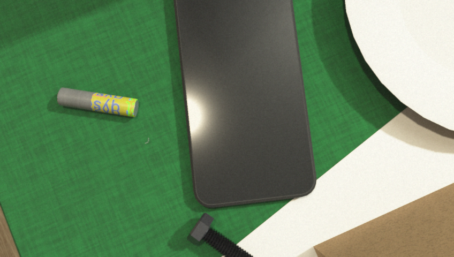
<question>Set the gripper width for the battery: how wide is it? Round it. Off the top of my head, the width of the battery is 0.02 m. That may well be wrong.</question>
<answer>0.01 m</answer>
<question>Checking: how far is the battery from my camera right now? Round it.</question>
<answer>0.23 m</answer>
